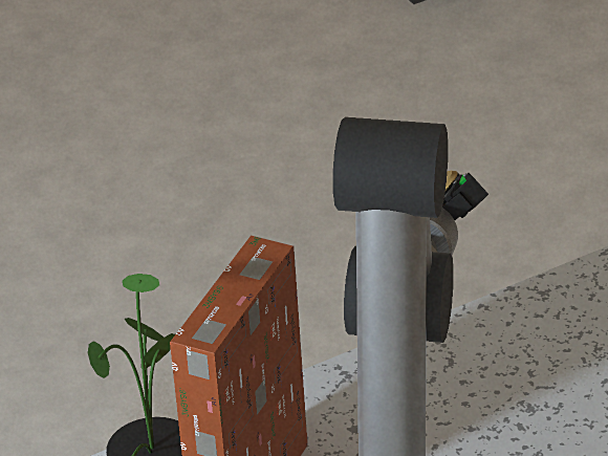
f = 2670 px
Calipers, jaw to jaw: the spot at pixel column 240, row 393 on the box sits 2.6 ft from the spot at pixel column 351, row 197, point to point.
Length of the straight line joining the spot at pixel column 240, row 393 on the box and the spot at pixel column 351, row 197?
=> 2.6 ft
